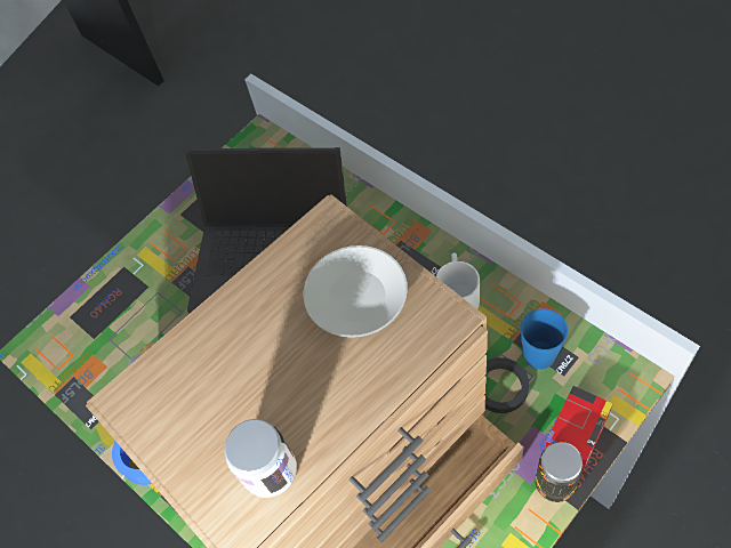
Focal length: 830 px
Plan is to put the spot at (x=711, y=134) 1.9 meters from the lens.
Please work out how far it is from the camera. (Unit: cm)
about 289 centimeters

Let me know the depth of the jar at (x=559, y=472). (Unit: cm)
about 132 centimeters

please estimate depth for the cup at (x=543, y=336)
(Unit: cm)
about 155 centimeters

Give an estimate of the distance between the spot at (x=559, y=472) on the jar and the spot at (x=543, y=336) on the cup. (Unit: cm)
about 31 centimeters

